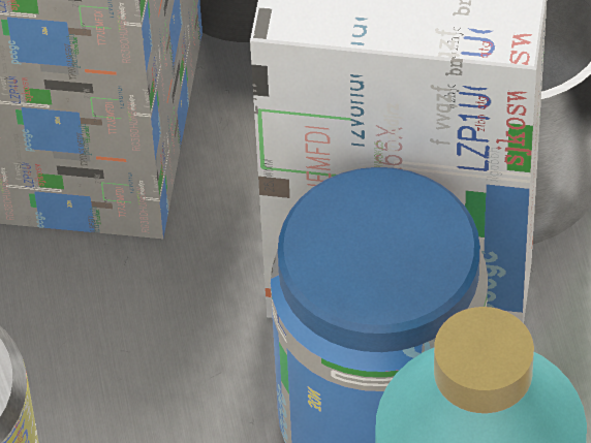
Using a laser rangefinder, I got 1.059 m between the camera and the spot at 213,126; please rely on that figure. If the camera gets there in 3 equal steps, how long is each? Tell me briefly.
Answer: That would be 0.353 m.
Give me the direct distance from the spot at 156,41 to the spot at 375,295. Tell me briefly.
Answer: Straight line: 0.122 m.
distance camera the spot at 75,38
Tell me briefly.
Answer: 0.952 m from the camera.
